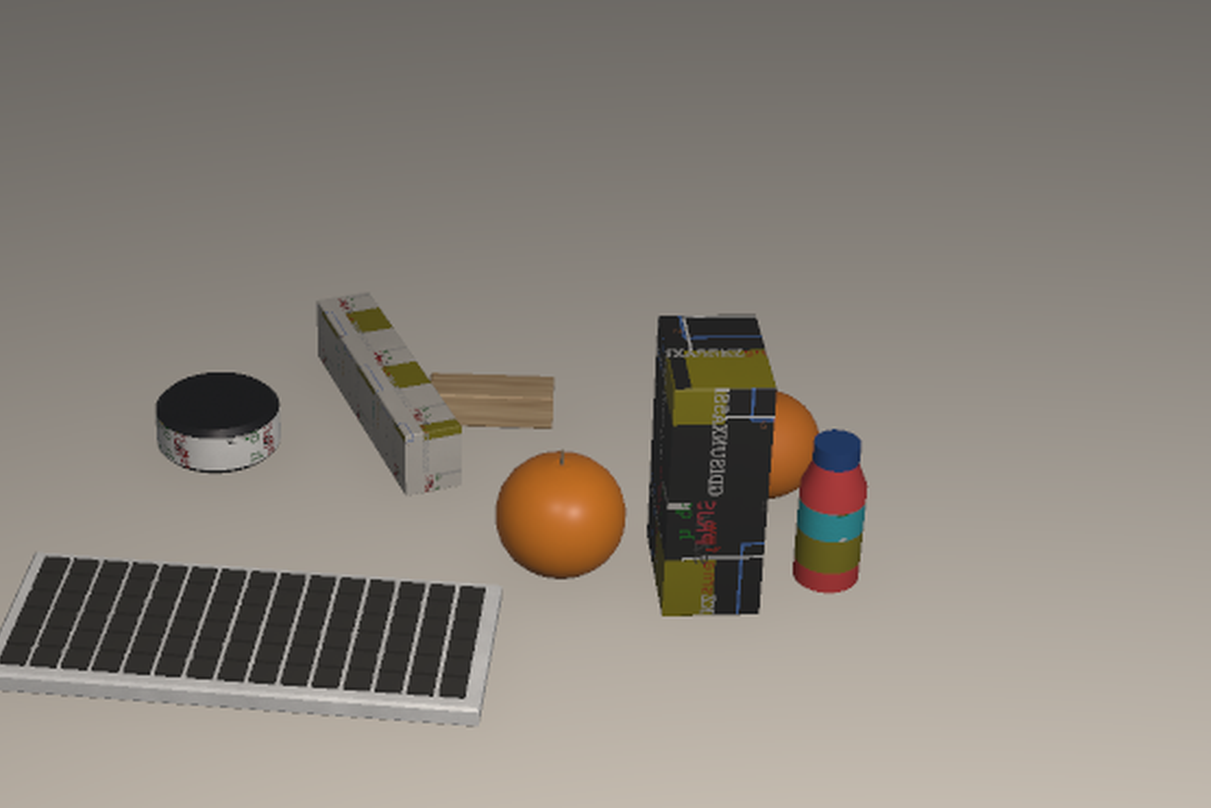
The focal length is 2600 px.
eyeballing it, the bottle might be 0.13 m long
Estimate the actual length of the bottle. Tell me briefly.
around 0.11 m

